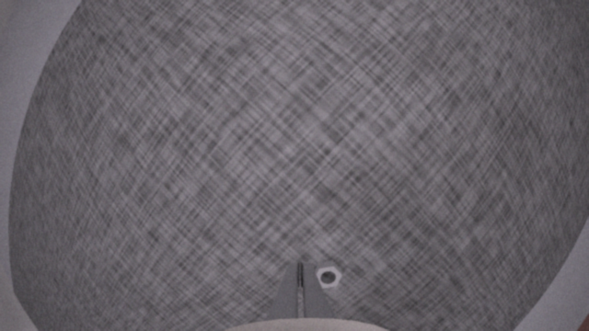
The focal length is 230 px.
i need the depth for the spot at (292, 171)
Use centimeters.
17.1 centimetres

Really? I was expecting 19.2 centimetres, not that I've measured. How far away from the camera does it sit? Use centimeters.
17.1 centimetres

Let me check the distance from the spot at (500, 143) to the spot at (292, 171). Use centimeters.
19.4 centimetres

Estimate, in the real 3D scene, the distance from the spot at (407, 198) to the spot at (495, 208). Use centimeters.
10.5 centimetres

